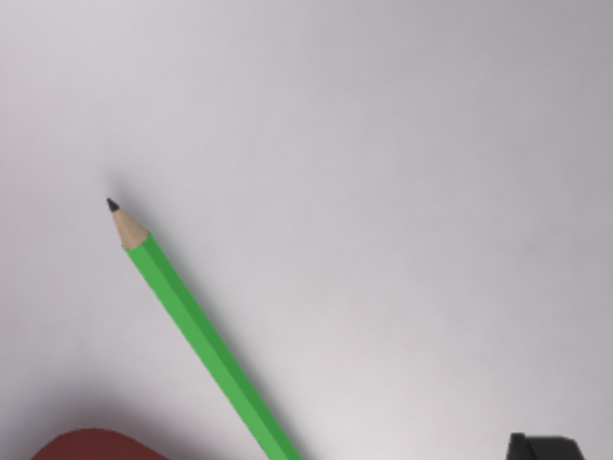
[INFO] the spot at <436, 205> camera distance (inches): 9
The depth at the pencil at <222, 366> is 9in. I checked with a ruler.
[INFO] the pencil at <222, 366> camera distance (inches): 9
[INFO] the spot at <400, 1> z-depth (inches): 7
